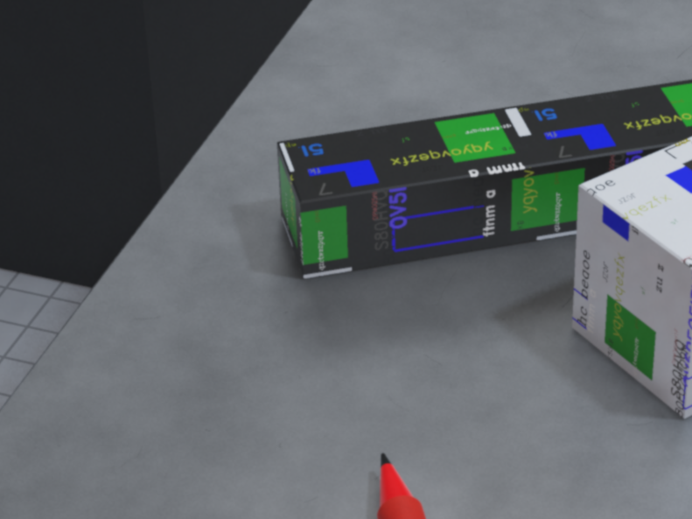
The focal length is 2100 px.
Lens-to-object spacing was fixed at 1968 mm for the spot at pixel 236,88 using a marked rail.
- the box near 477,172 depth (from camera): 860 mm
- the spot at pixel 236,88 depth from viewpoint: 1968 mm
